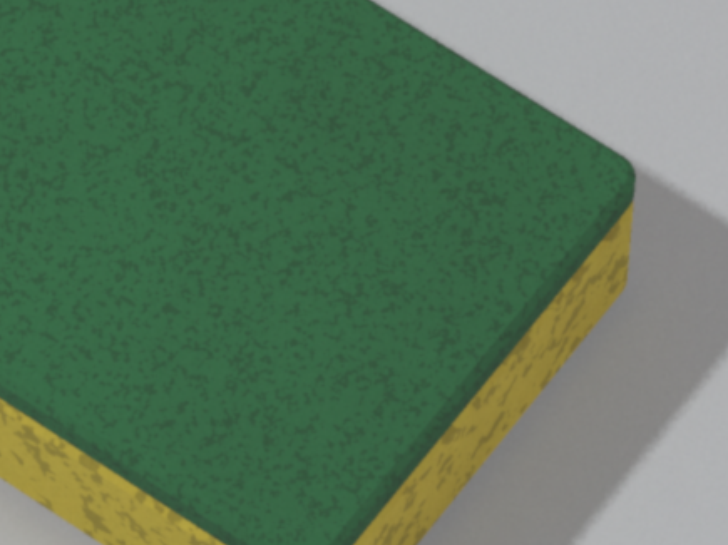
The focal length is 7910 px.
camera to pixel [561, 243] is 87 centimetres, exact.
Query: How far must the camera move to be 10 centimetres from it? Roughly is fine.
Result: 77 centimetres
